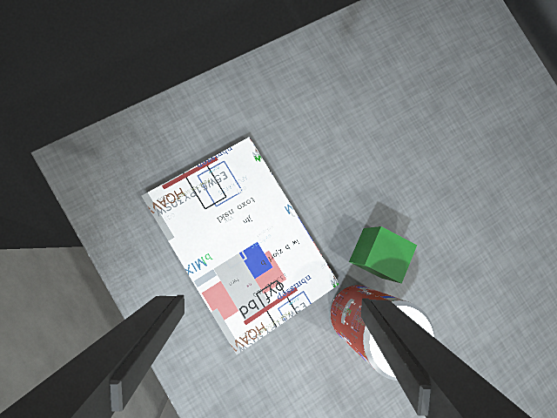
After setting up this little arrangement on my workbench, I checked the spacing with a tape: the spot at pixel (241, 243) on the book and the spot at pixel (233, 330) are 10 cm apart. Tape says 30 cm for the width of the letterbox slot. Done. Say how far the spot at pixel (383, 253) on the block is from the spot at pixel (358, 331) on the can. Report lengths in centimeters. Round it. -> 10
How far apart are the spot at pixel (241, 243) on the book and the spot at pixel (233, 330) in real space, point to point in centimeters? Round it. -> 10
